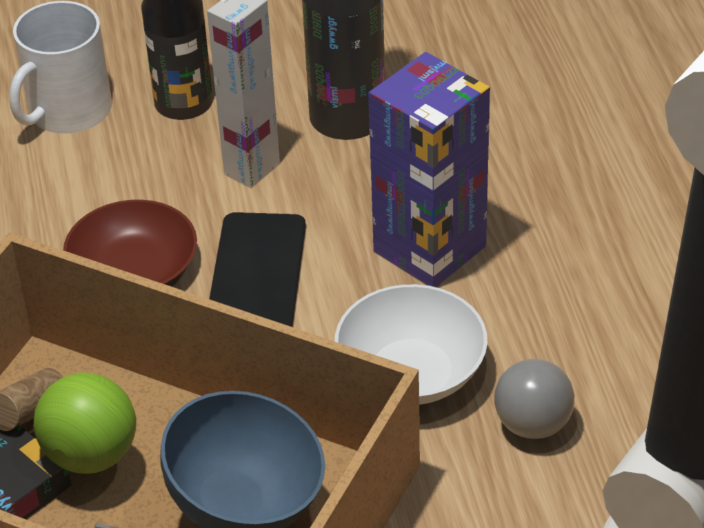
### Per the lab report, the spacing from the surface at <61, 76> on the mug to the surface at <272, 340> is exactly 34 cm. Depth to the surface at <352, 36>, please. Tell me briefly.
139 cm from the camera.

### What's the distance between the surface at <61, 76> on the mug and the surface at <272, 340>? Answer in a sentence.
The stated value is 34 cm.

